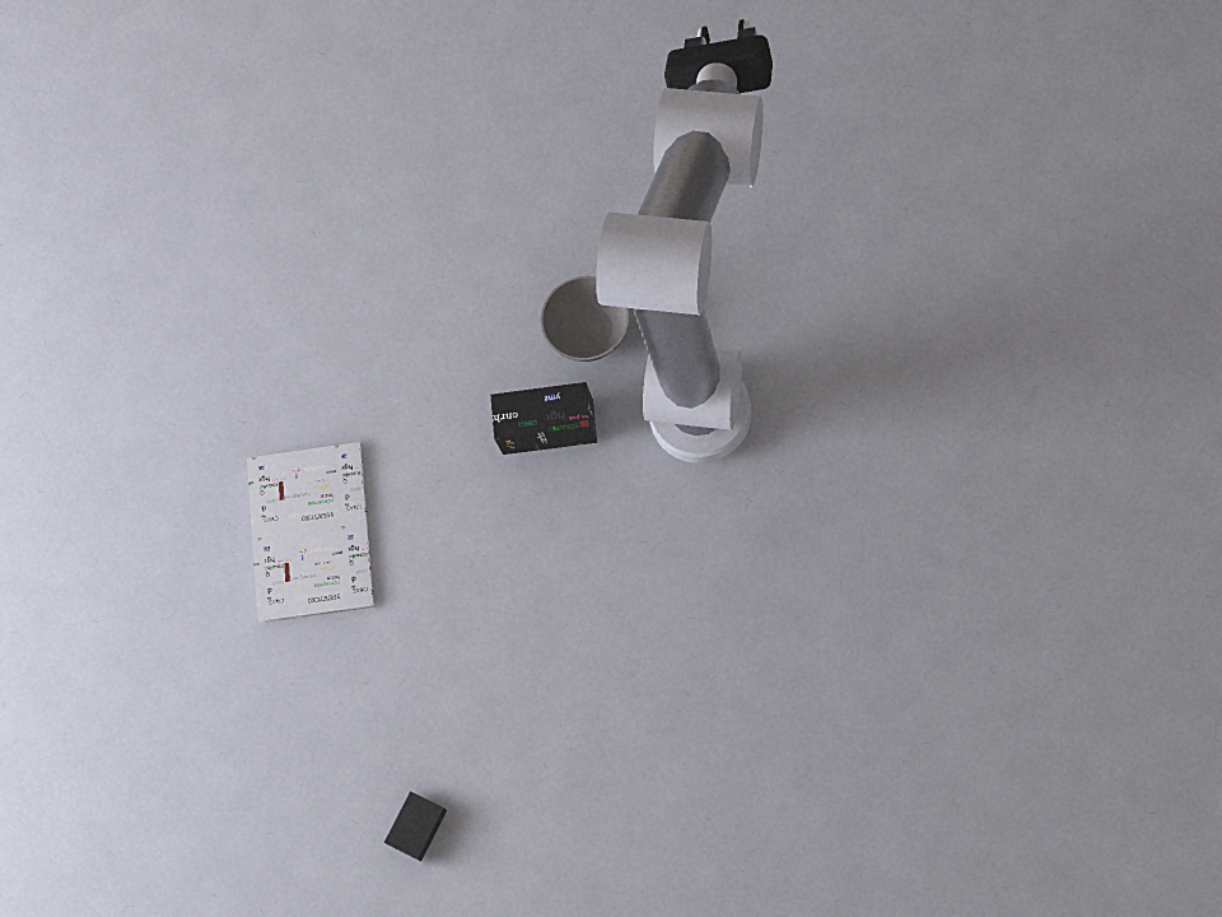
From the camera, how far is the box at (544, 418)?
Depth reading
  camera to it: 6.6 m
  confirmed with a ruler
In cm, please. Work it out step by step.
Depth ≈ 660.0 cm (given)
Answer: 660.0 cm
